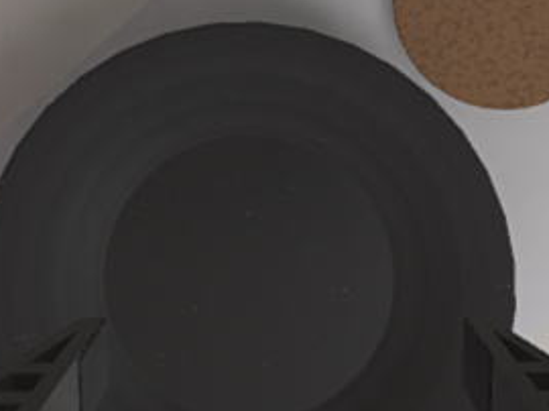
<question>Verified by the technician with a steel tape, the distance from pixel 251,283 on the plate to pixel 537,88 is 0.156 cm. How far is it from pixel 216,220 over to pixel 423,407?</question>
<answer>around 0.122m</answer>
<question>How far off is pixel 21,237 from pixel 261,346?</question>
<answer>around 0.117m</answer>
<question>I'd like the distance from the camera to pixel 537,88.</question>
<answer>around 0.285m</answer>
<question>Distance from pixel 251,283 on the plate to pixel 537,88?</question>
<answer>That 0.156 cm doesn't fit this picture. I'd estimate 0.156m.</answer>
